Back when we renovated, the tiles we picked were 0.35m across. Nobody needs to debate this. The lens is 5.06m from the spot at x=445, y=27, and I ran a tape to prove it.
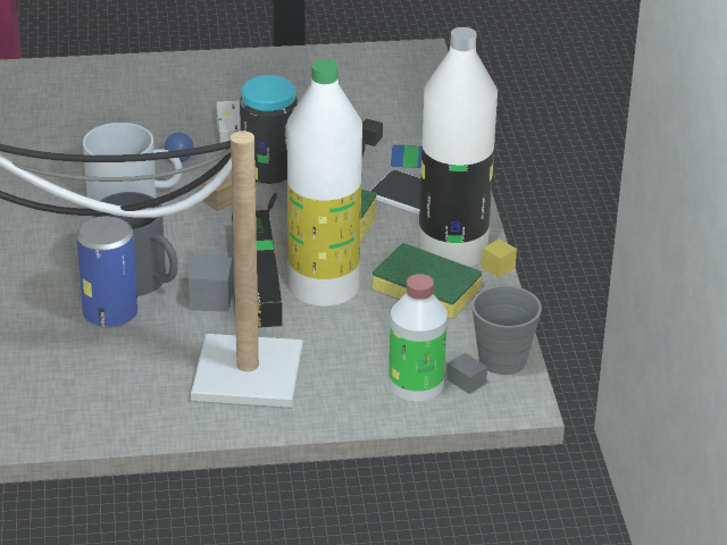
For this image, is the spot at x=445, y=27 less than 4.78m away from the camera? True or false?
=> false
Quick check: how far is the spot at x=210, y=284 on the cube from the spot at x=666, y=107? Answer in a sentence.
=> I get 0.89m.
